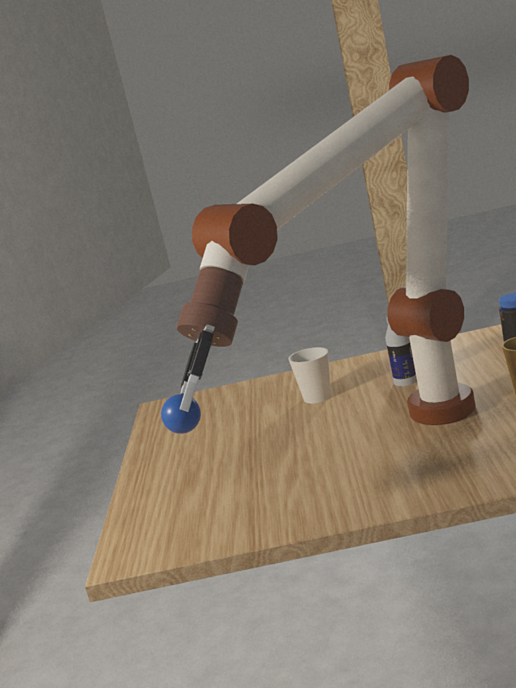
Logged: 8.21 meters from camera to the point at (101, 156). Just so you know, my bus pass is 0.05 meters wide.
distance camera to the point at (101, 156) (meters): 8.21
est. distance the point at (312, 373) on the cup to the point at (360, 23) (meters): 2.52
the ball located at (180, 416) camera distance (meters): 1.69
